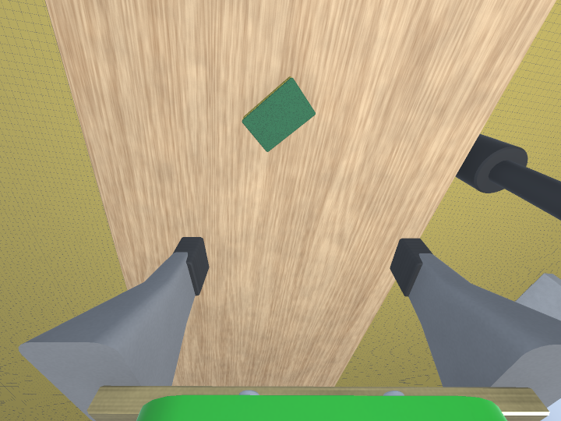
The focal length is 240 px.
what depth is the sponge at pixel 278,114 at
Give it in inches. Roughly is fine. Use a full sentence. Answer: The distance from the camera to the sponge at pixel 278,114 is 13 inches.
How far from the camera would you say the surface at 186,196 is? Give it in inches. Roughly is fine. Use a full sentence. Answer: In camera coordinates, the surface at 186,196 has a depth of 17 inches.
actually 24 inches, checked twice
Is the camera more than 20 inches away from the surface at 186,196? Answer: yes
